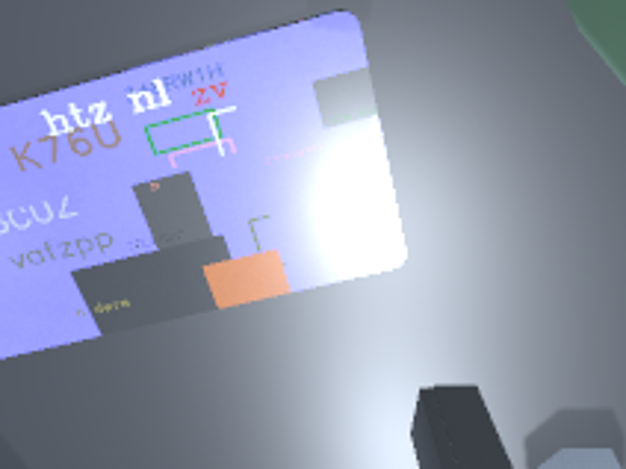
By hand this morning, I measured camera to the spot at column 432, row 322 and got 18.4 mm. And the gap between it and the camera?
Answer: 18.4 mm can't be right. It looks like about 18.4 centimeters.
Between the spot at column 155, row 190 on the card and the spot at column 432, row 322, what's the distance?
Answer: 6.4 centimeters
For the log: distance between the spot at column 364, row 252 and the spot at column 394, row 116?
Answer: 2.8 centimeters
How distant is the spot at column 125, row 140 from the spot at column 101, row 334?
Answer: 4.6 centimeters
